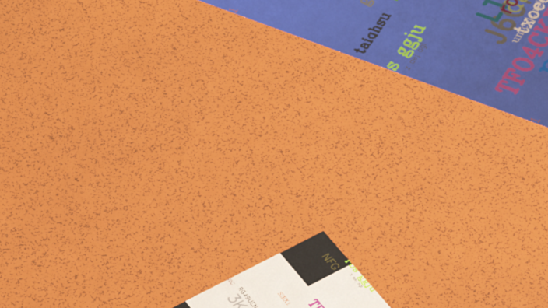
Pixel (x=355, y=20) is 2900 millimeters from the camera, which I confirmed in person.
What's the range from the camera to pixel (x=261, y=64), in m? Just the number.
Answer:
1.61
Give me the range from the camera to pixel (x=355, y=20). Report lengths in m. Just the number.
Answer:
2.9
